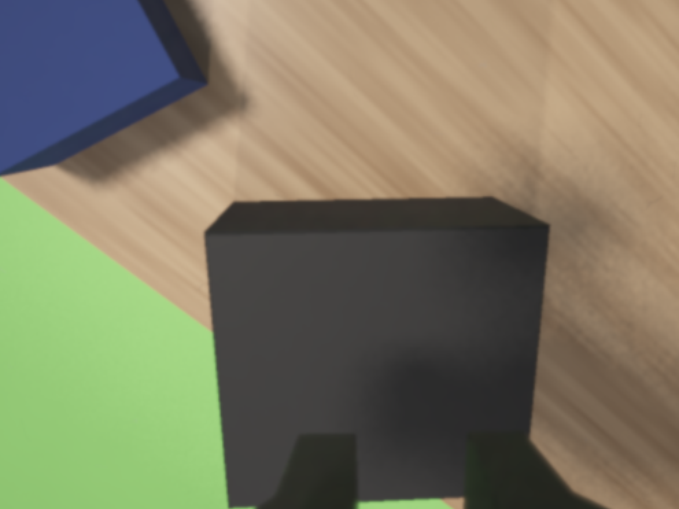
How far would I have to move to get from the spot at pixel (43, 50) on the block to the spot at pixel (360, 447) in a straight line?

13.2 cm

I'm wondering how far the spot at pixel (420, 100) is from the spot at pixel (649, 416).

15.3 cm

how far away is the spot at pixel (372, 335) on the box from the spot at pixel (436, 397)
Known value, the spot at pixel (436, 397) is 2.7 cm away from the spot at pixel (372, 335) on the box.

2.7 cm

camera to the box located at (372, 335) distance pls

14.9 cm

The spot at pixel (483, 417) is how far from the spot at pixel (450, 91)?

10.6 cm

